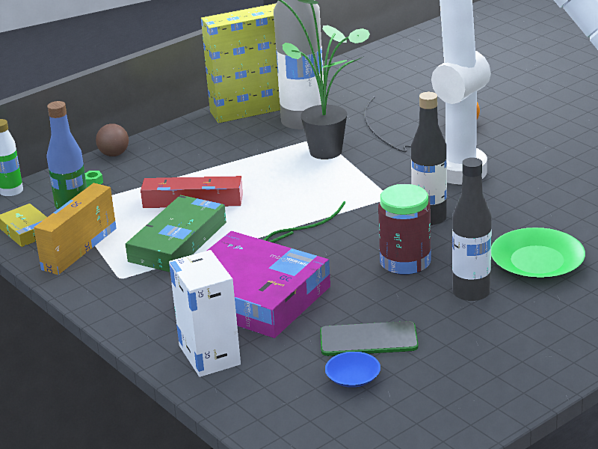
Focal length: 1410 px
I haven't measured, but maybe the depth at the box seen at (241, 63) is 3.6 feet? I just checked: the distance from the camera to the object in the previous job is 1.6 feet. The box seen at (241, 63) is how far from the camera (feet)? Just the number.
9.1
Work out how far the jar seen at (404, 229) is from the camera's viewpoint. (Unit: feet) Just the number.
7.4
